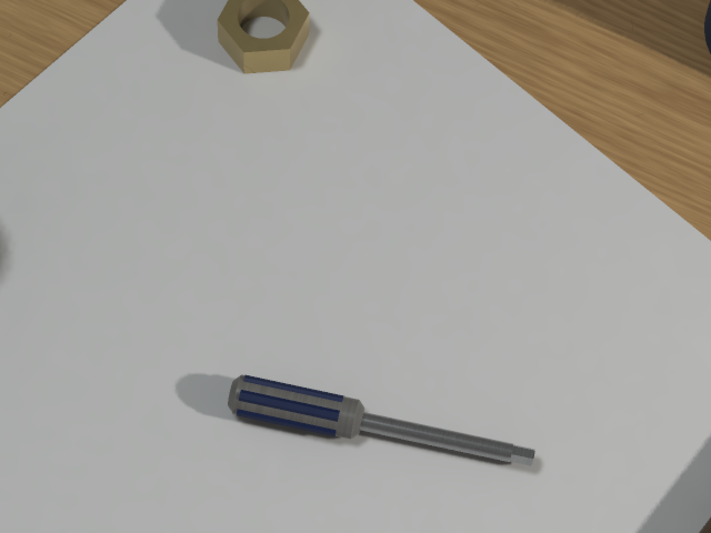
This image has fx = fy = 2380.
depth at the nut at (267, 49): 44.5 inches
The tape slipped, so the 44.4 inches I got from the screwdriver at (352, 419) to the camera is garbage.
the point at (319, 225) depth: 43.9 inches
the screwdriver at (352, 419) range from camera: 41.4 inches
